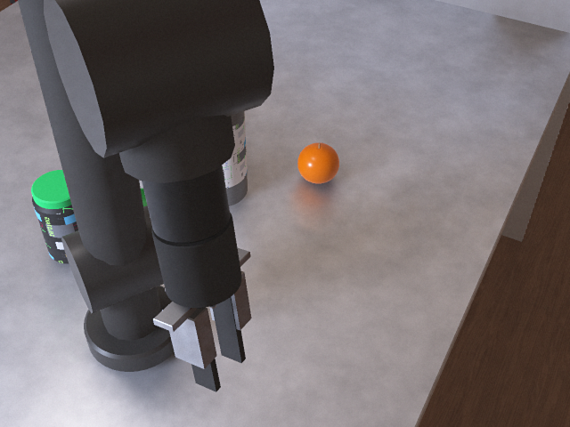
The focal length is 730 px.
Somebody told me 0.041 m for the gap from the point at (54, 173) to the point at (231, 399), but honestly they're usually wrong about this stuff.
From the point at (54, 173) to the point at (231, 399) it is 0.406 m.
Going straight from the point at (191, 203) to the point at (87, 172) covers 0.288 m.
